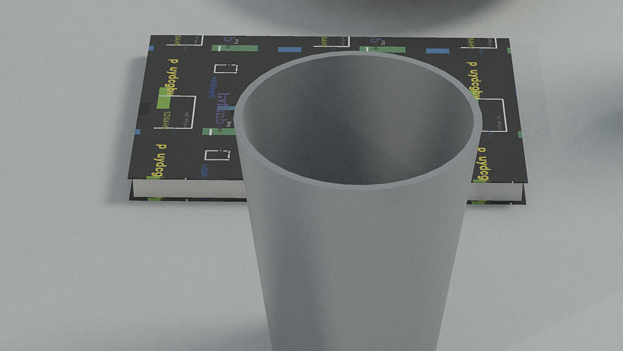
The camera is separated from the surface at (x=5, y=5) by 0.953 metres.
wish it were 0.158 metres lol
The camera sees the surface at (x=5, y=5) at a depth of 0.953 metres.
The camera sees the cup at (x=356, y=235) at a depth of 0.645 metres.
